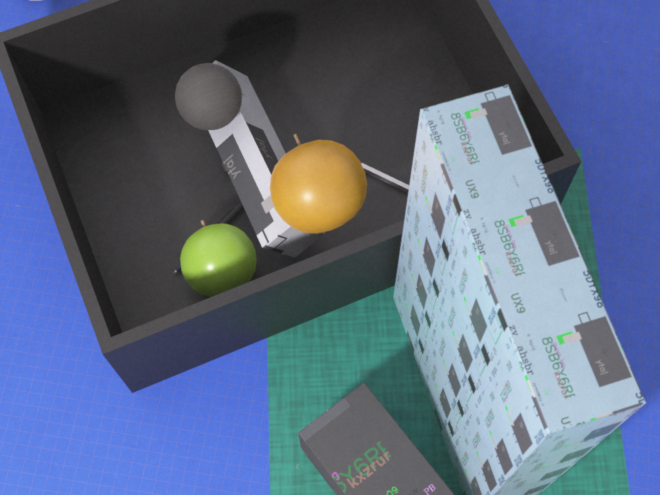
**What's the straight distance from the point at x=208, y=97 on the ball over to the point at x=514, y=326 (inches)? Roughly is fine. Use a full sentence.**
Measured point to point, the point at x=208, y=97 on the ball and the point at x=514, y=326 are 16 inches apart.

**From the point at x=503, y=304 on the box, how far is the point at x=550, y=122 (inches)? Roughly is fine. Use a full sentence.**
A string stretched from the point at x=503, y=304 on the box to the point at x=550, y=122 would measure 13 inches.

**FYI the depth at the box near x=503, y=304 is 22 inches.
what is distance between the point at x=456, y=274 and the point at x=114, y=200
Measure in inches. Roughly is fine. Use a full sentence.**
The distance from the point at x=456, y=274 to the point at x=114, y=200 is 16 inches.

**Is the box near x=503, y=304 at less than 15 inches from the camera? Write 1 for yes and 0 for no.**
0

